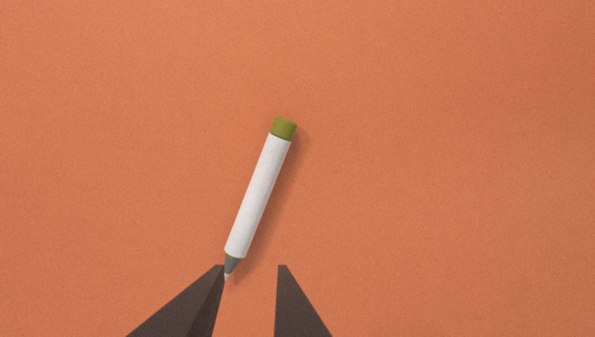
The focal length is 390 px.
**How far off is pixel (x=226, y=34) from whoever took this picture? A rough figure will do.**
About 18 cm

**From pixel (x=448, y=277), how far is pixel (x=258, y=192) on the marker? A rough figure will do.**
About 11 cm

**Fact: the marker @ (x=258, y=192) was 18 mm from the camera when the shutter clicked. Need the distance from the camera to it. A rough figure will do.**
That 18 mm doesn't fit this picture. I'd estimate 18 cm.

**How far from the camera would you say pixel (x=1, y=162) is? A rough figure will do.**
About 19 cm

